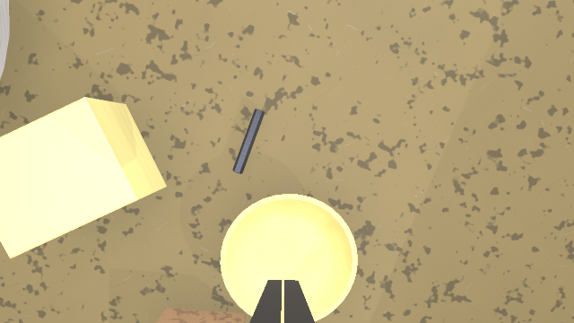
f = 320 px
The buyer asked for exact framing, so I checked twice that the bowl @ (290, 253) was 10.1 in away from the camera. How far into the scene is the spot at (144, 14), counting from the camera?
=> About 9.6 in
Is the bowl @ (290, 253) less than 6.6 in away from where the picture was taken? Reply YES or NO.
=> NO
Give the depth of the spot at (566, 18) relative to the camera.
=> About 9.7 in
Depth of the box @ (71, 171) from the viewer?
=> About 7.9 in
